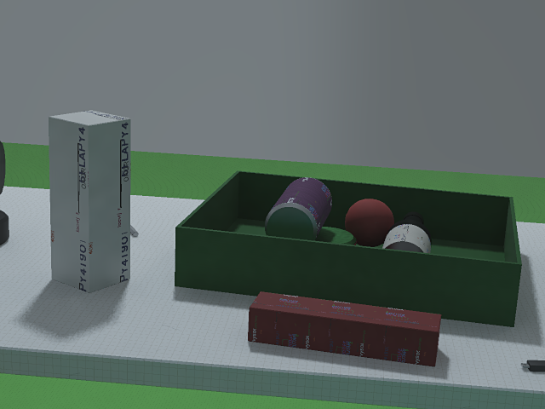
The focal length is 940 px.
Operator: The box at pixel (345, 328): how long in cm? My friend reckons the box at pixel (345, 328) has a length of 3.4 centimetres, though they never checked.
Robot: 19.6 cm.
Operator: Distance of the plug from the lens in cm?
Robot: 95 cm.
